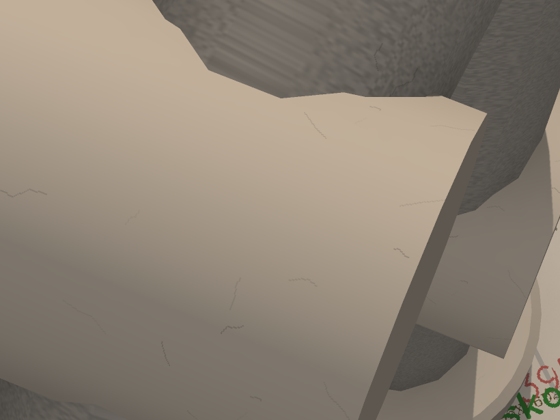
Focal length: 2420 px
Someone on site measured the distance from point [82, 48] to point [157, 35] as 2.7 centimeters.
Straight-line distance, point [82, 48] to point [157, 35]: 2.7 centimeters.
